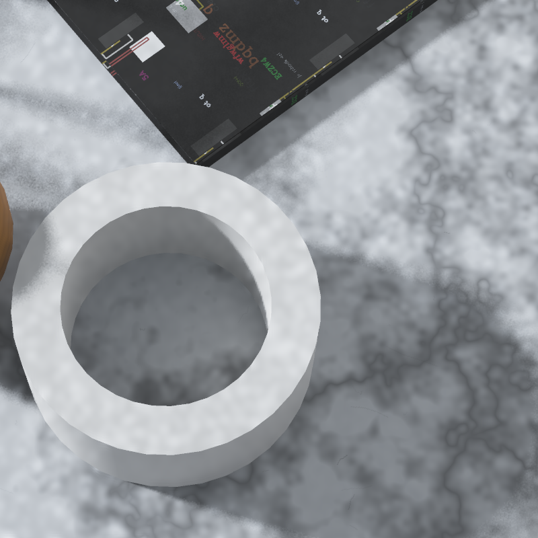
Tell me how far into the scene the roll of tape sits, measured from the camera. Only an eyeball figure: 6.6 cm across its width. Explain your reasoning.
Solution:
True size ≈ 11.0 cm
Endpoints: (25, 371), (316, 274)
Size in the image = sqrt((316 - 25)^2 + (371 - 274)^2) = 307 px
Focal length ≈ 1780 px
Depth = focal length * true size / size in the image = 1780 * 11.0 / 307 = 63.8 cm
